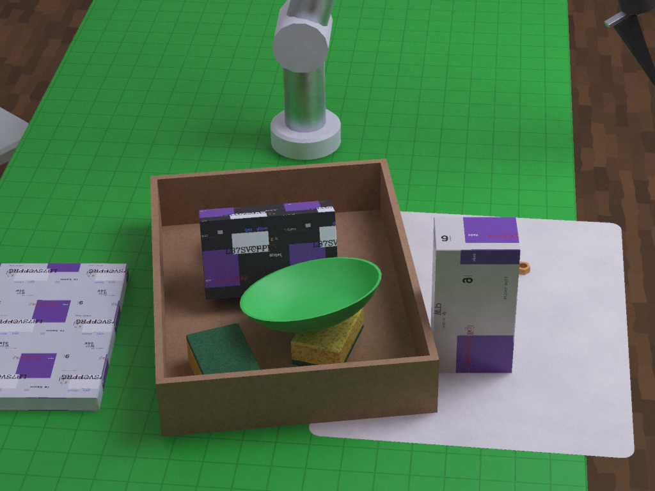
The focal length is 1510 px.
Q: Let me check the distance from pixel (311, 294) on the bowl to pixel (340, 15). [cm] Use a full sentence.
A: In the real scene, pixel (311, 294) on the bowl and pixel (340, 15) are separated by 78 cm, point to point.
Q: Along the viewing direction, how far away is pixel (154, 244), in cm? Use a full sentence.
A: Seen from the camera, pixel (154, 244) lies at a depth of 178 cm.
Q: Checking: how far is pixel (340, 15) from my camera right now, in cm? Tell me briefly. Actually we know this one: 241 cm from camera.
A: In camera coordinates, pixel (340, 15) has a depth of 241 cm.
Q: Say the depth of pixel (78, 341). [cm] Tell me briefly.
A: In camera coordinates, pixel (78, 341) has a depth of 172 cm.
